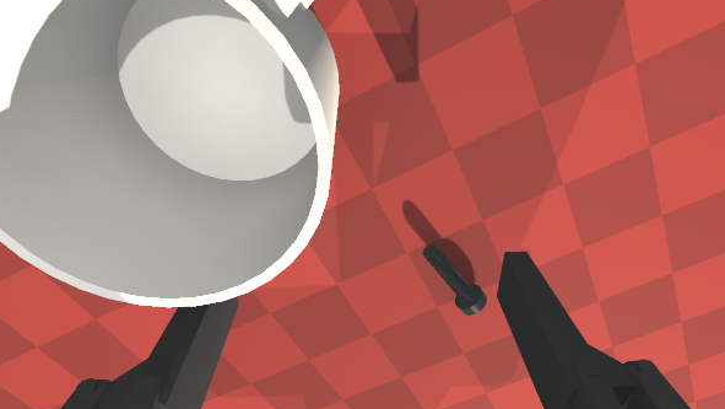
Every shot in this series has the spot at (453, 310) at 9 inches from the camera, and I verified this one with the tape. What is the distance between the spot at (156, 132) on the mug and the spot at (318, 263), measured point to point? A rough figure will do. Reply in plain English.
I get 4 inches.

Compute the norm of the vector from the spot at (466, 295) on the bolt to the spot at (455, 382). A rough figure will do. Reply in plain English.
It comes to 3 inches.

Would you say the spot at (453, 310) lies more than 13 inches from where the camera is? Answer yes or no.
no

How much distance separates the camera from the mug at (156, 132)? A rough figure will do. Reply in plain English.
7 inches from the camera.

